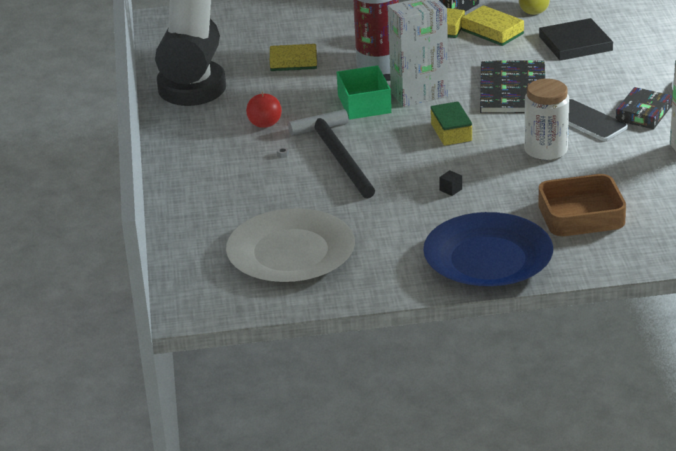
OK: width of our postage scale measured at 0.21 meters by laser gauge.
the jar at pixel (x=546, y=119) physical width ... 0.08 meters
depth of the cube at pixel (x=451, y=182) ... 3.07 meters
